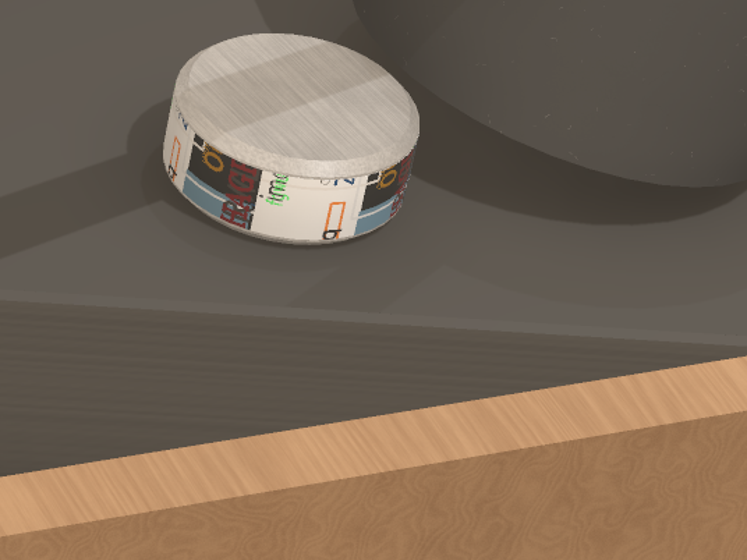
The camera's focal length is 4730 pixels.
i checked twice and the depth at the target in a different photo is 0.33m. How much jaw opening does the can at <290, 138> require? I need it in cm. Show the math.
Distance from the camera ~ 160.9 cm
Edge pixels: (169, 114), (411, 163)
Size in the image = sqrt((411 - 169)**2 + (163 - 114)**2) = 247 px
True size = distance from the camera * size in the image / focal length = 160.9 * 247 / 4730 = 8.4 cm
